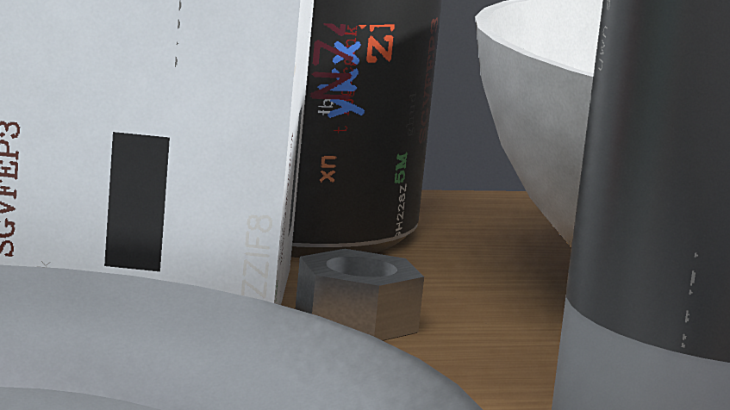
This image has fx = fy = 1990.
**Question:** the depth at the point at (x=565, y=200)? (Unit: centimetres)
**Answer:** 44.4

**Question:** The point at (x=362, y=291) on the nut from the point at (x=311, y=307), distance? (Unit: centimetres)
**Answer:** 1.3

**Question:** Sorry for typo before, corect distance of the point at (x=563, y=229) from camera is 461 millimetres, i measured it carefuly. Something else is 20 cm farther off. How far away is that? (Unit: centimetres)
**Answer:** 66.1

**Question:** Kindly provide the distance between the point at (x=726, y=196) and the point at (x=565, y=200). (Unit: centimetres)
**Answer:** 12.5

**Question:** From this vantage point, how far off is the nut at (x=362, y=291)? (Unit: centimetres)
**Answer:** 44.5

